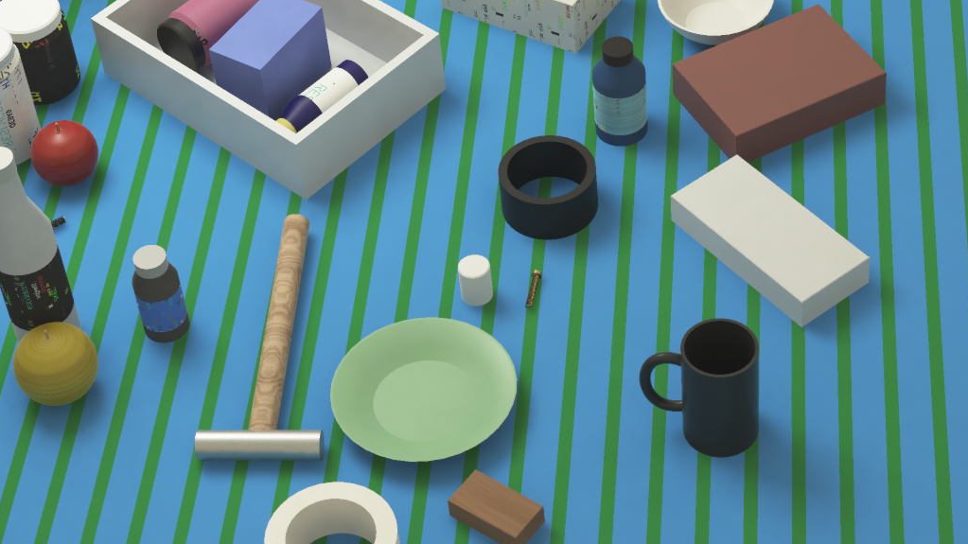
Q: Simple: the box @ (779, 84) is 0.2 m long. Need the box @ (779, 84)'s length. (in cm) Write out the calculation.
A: Actual span ≈ 20.0 cm (your figure)
No estimate is needed, so the answer is 20.0 cm.
